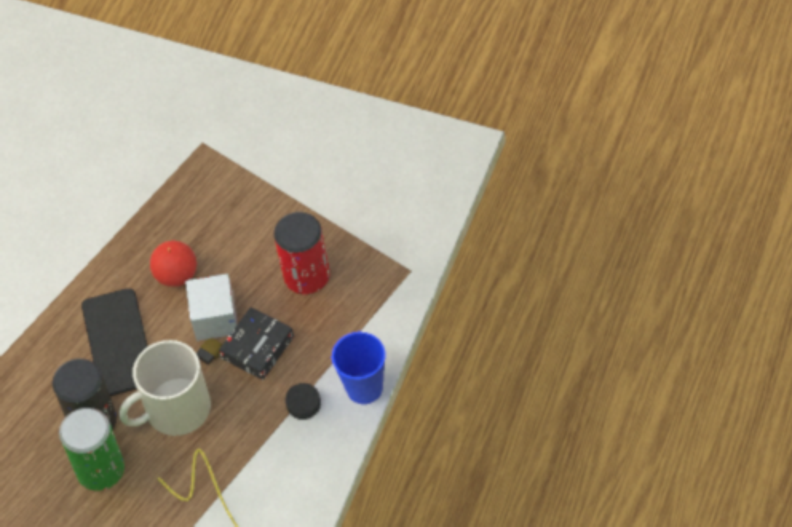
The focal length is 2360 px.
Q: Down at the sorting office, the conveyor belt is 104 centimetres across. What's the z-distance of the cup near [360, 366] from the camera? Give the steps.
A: Real size ≈ 6.7 cm
Edge pixels: (336, 368), (384, 368)
Size in the image = 384 - 336 = 48 px
Depth = focal length · real size / size in the image = 2360 · 6.7 / 48 = 329.4 cm
